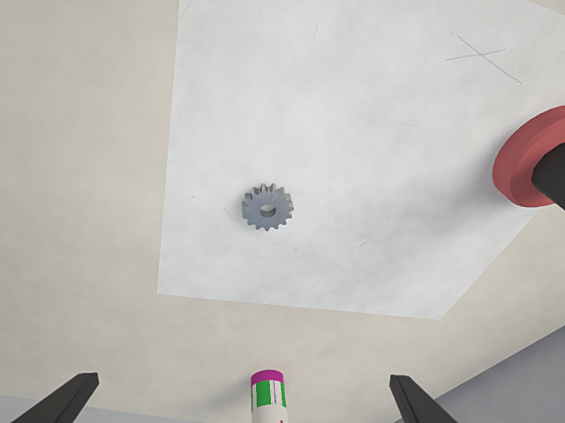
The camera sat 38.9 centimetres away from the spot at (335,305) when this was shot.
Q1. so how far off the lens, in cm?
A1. The depth is 38.9 centimetres.

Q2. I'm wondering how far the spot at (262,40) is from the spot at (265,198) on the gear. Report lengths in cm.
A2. Straight line: 11.8 centimetres.

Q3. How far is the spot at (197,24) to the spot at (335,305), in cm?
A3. I get 31.7 centimetres.

